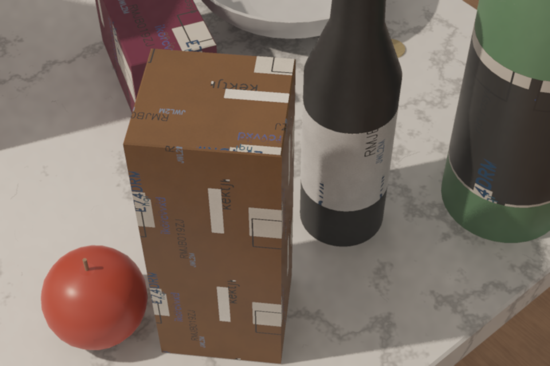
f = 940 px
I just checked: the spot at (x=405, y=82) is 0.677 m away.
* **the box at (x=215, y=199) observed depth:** 0.422 m
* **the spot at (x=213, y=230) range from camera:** 0.439 m
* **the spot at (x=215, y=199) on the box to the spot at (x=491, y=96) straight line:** 0.174 m
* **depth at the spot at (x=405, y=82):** 0.677 m
